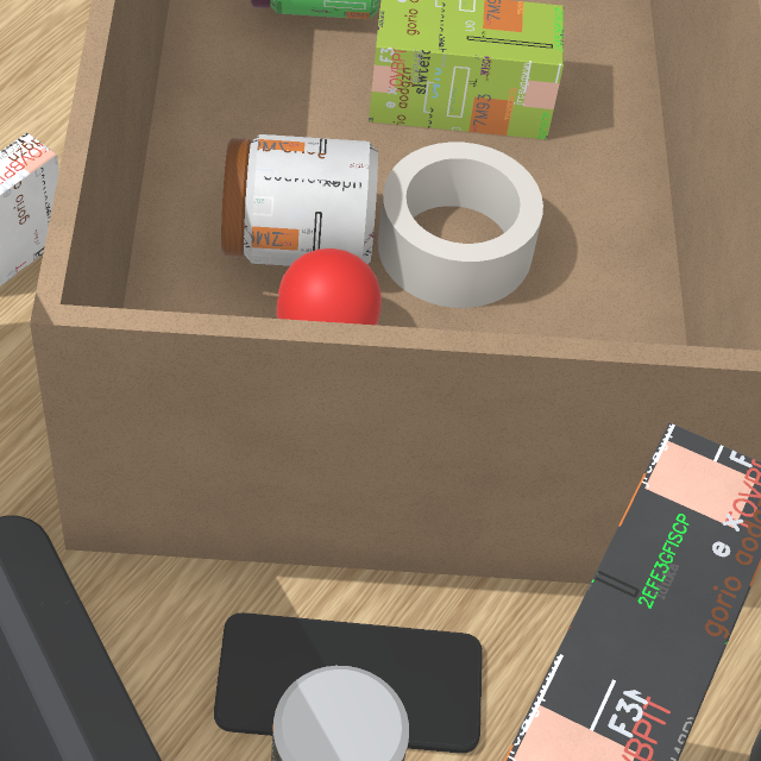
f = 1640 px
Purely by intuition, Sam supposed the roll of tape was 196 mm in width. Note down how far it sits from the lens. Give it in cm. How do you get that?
Physical size ≈ 10.3 cm
Endpoints: (380, 215), (536, 234)
Apparent size = sqrt((536 - 380)^2 + (234 - 215)^2) = 157 px
Depth = focal length * physical size / apparent size = 1640 * 10.3 / 157 = 107.6 cm
